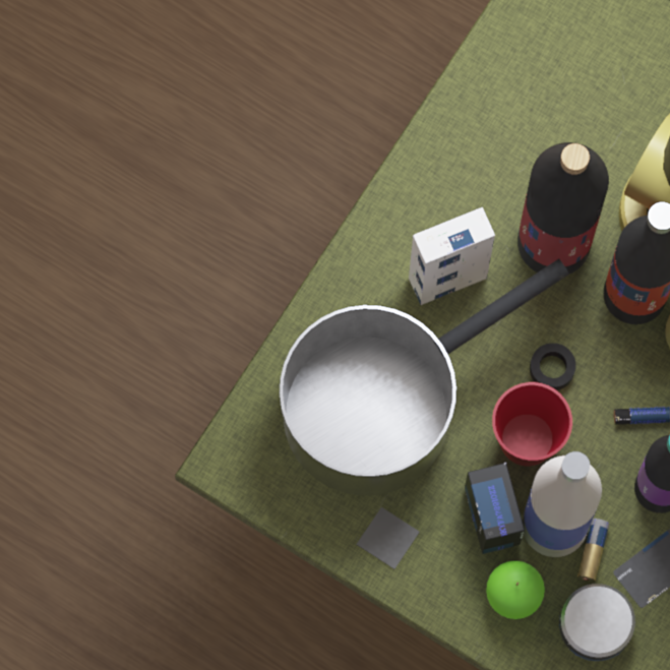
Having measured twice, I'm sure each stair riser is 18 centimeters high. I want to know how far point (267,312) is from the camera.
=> 437 centimeters
